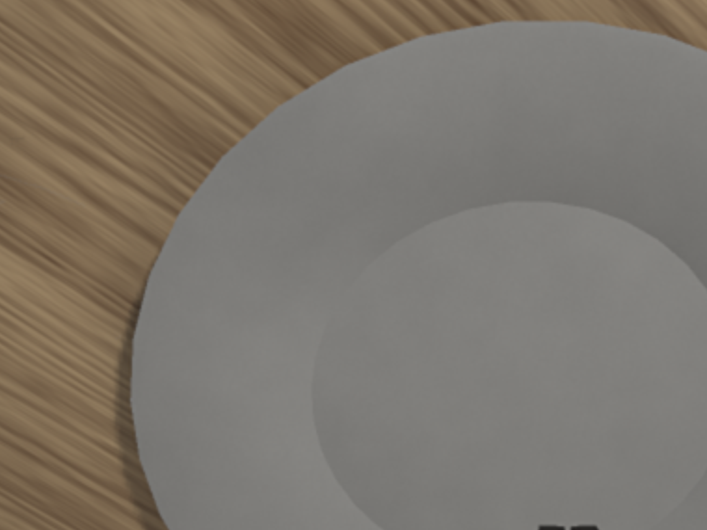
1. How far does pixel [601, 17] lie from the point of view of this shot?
about 14.7 centimetres
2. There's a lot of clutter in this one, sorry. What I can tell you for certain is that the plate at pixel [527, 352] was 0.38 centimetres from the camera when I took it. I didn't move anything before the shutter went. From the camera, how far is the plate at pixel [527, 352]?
About 17.2 centimetres, going by the photo. Is 0.38 centimetres a typo?
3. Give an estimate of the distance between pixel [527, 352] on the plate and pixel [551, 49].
about 7.1 centimetres
